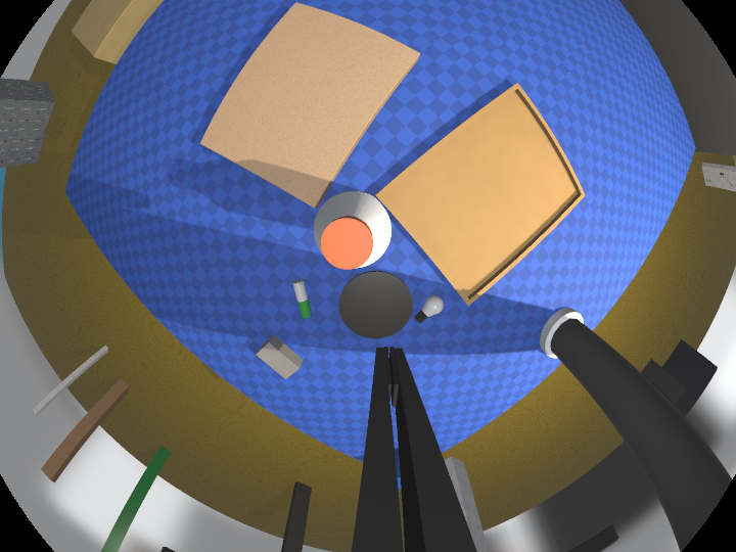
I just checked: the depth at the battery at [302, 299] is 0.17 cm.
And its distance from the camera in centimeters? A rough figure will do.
0.17 cm can't be right. It looks like about 32 cm.
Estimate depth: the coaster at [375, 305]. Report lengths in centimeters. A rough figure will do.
approx. 33 cm
